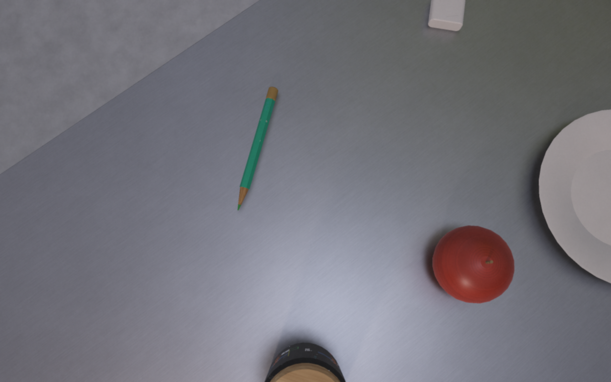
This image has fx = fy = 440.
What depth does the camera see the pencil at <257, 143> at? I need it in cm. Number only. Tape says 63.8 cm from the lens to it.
63.8
